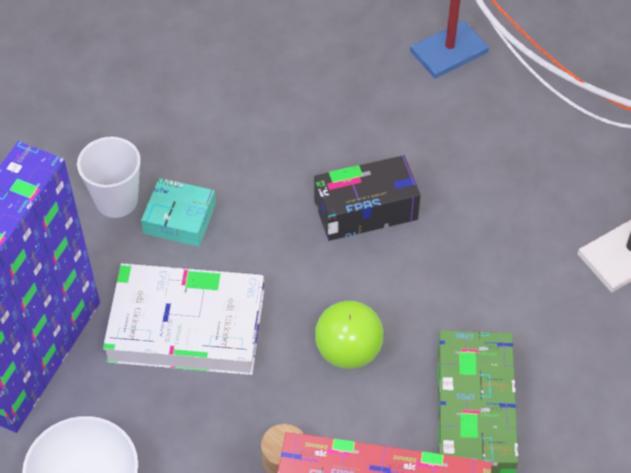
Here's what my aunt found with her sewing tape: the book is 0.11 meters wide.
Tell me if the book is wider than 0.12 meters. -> No.
